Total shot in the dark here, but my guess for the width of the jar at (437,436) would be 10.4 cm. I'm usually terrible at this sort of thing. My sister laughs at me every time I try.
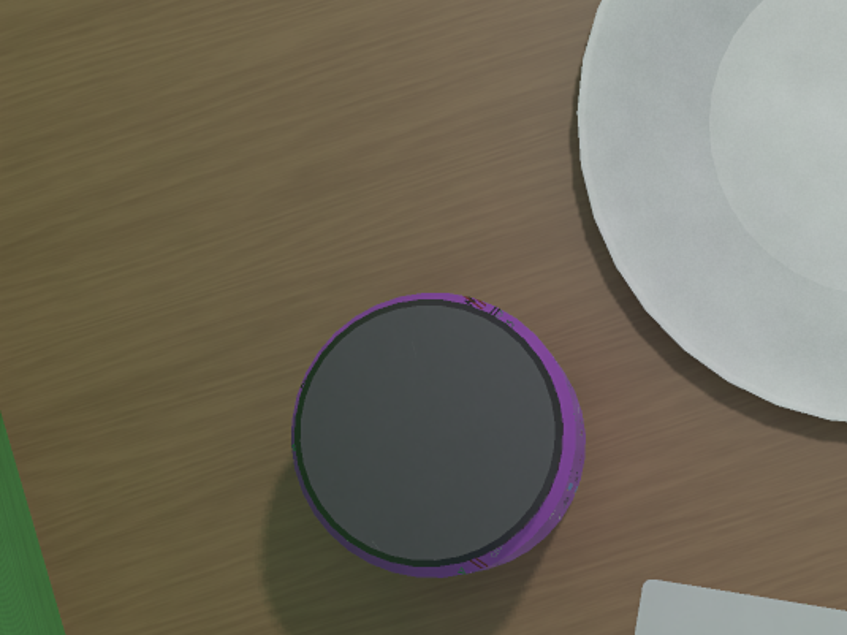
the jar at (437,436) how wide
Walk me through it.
Depth ≈ 83.1 cm
Endpoints: (300, 480), (572, 390)
Span in pixels = √((572 − 300)² + (480 − 390)²) = 287 px
Focal length ≈ 2800 px
Physical span = depth × span in pixels ÷ focal length = 83.1 × 287 ÷ 2800 = 8.5 cm
